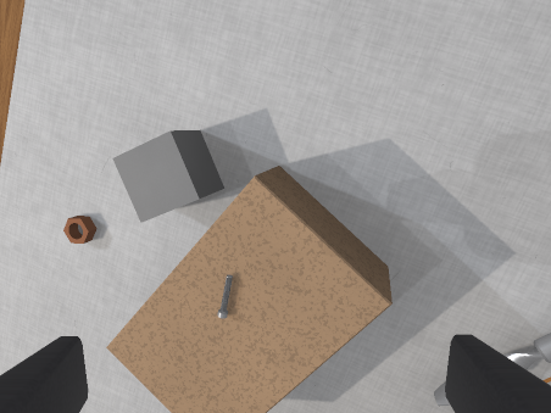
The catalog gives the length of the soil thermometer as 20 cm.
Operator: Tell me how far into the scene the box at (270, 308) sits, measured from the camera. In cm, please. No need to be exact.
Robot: Depth: 19 cm.
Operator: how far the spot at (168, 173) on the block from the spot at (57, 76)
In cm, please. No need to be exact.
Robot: Just about 11 cm.
